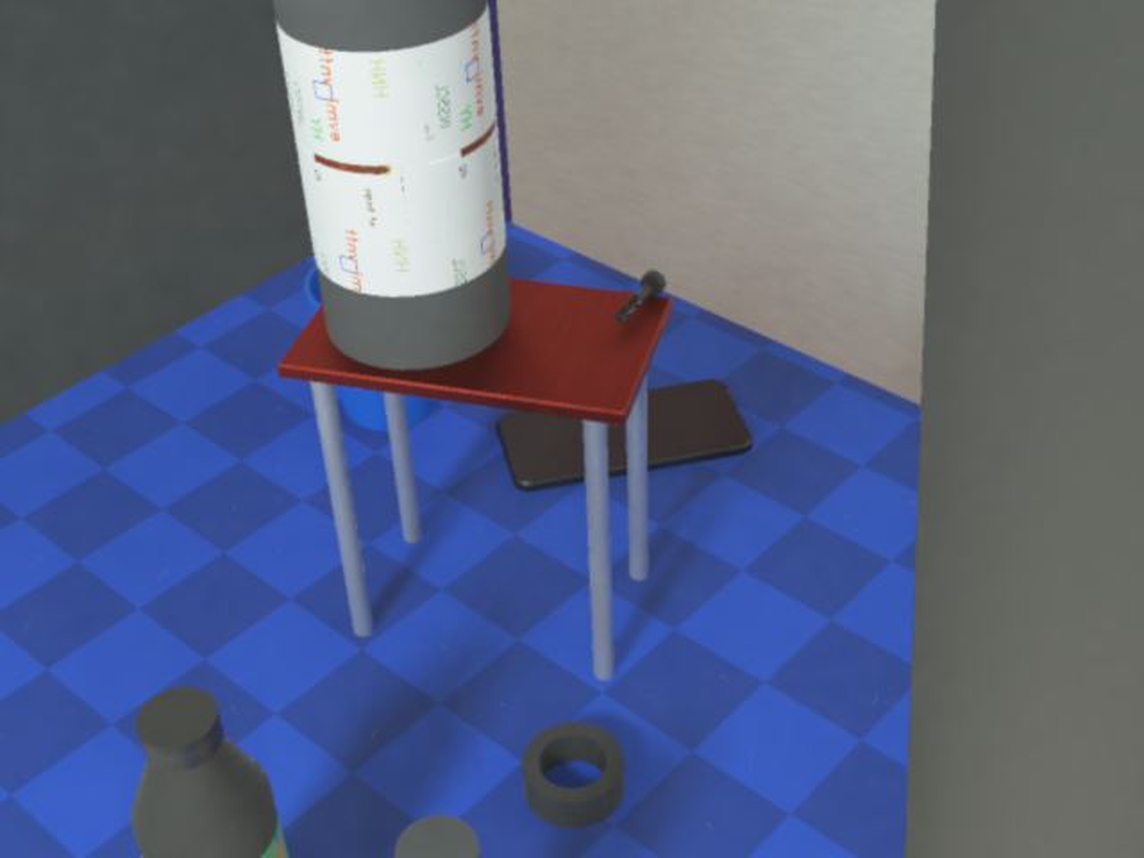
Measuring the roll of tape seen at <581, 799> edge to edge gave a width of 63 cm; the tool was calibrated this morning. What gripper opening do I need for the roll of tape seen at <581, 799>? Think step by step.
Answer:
63 cm can't be right, so I'll go by the picture.
Depth ≈ 73.2 cm
Edges: (522, 775), (622, 775)
Apparent span = 622 - 522 = 100 px
Focal length ≈ 1570 px
Actual span = depth × apparent span / focal length = 73.2 × 100 / 1570 = 4.7 cm
